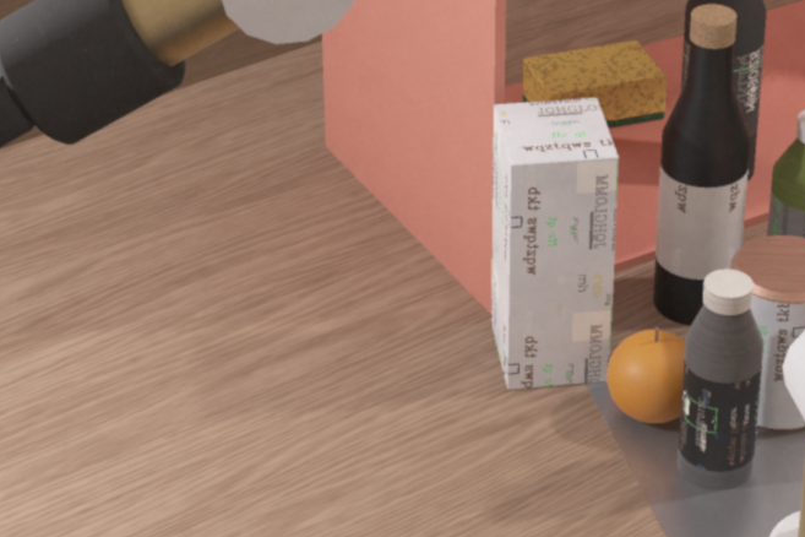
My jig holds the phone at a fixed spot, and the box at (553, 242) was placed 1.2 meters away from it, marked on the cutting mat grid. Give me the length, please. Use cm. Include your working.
Distance = 120.0 cm (from the question)
Endpoints: (553, 386), (556, 101)
Size in the image = √((556 − 553)² + (386 − 101)²) = 285 px
Focal length ≈ 2330 px
Actual size = distance × size in the image / focal length = 120.0 × 285 / 2330 = 14.7 cm
